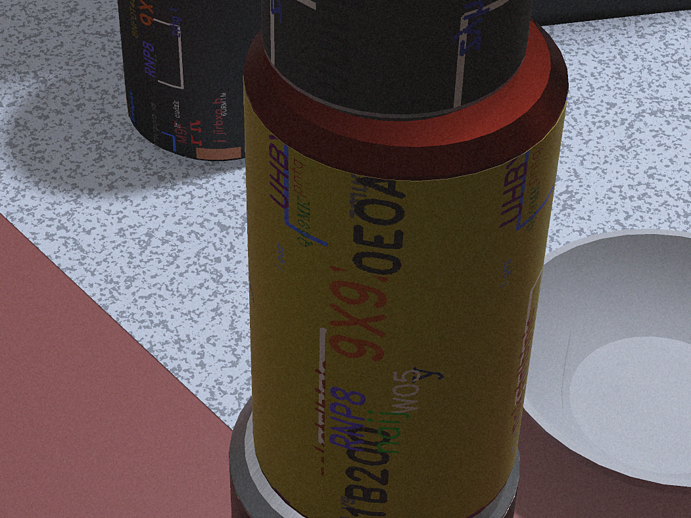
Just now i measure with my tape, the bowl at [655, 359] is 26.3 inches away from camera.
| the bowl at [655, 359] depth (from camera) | 26.3 inches |
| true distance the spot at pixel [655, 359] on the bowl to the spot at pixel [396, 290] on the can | 13.3 inches |
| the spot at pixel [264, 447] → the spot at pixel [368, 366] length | 2.4 inches |
